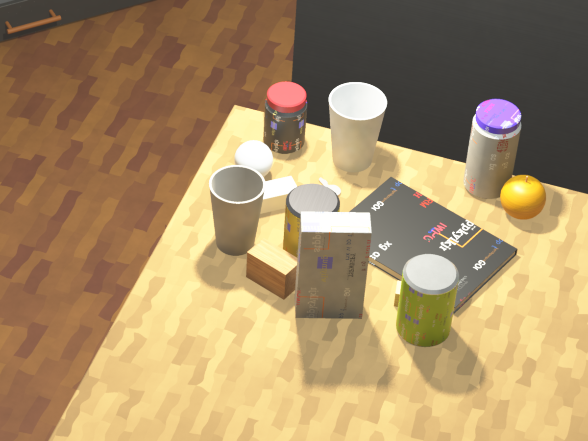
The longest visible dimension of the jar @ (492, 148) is 0.15 m.
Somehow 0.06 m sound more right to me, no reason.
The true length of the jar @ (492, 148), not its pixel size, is 0.15 m.
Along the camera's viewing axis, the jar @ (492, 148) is 2.51 m out.
